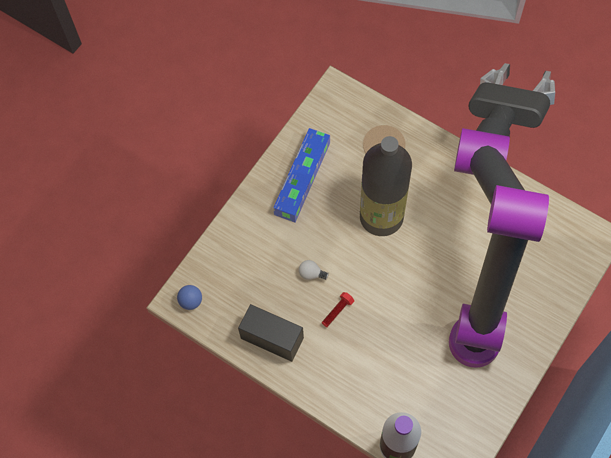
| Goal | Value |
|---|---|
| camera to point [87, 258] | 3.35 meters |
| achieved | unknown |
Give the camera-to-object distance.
approximately 3.02 meters
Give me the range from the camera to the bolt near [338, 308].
approximately 2 meters
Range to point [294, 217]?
approximately 2.07 meters
